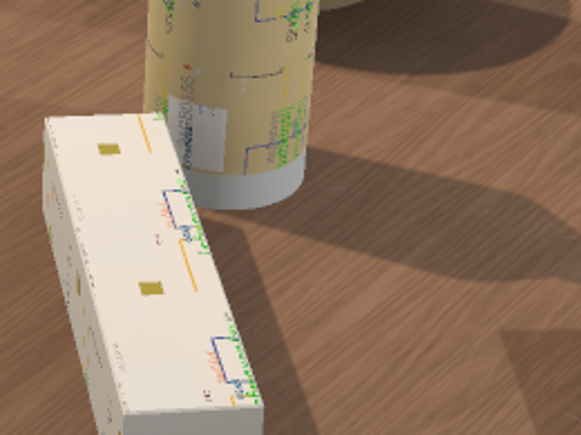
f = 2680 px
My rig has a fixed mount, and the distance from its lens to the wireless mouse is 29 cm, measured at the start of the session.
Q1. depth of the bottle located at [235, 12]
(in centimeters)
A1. about 96.2 cm

